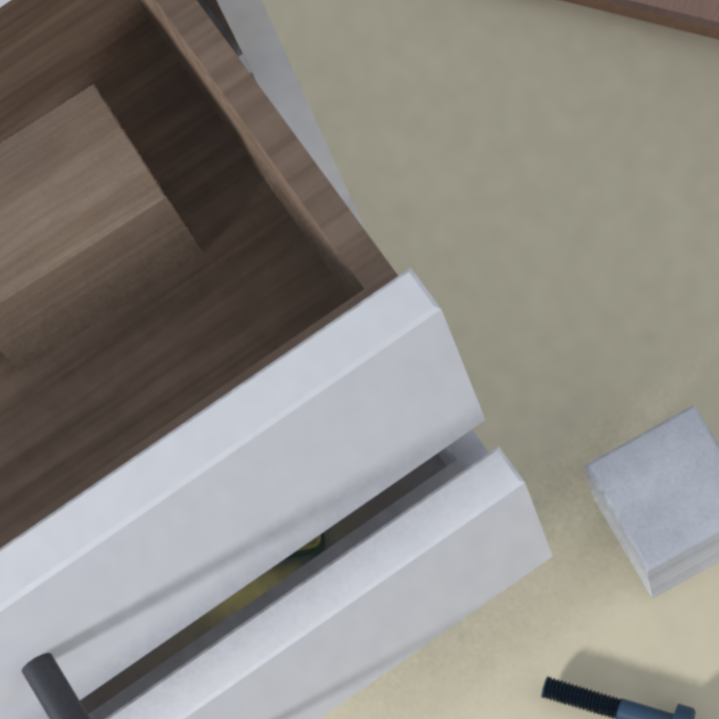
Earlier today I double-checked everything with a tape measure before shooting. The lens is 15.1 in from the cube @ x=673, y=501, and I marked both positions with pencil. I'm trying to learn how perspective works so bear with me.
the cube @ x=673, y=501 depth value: 15.1 in
